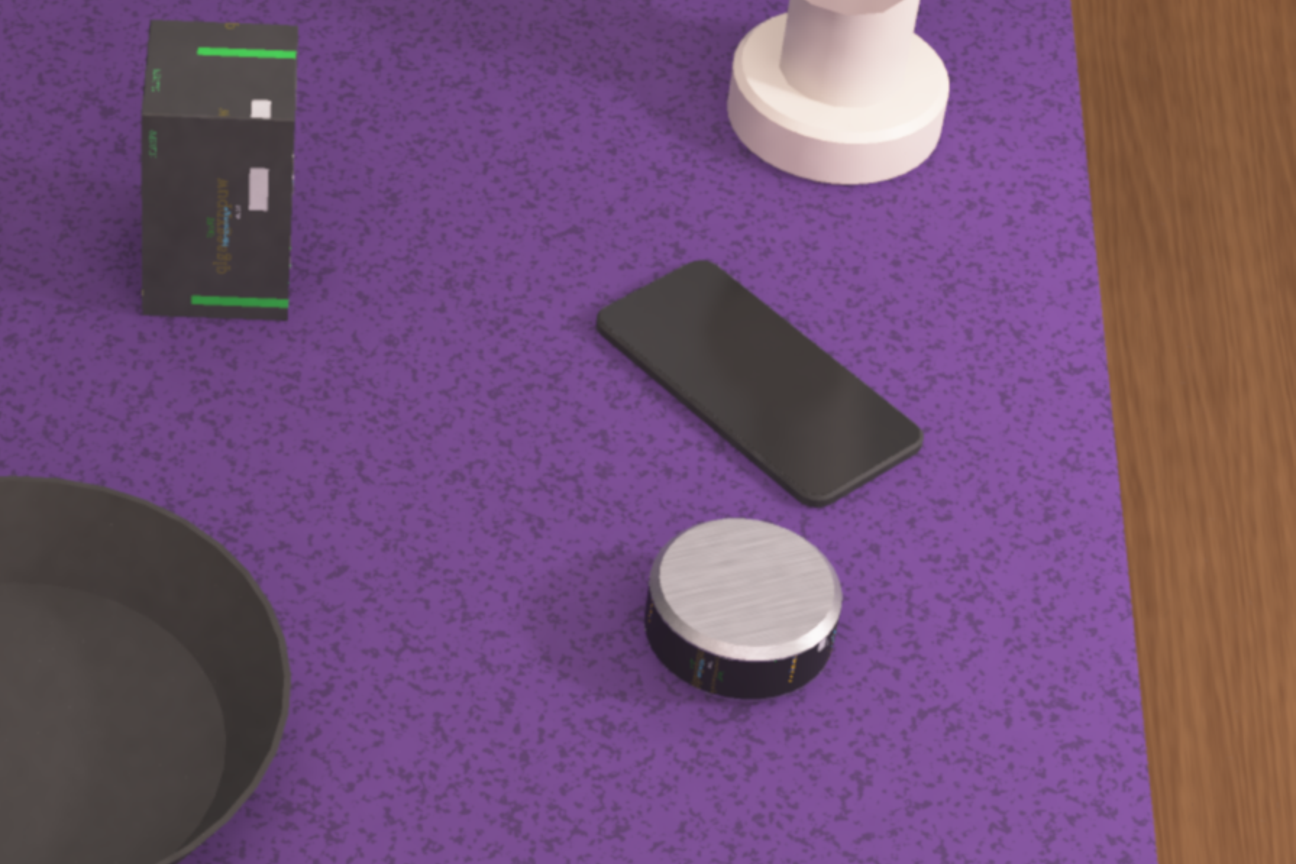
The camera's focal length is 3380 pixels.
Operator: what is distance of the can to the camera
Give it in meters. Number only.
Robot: 1.48
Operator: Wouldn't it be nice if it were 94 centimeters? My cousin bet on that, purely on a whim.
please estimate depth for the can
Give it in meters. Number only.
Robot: 1.48
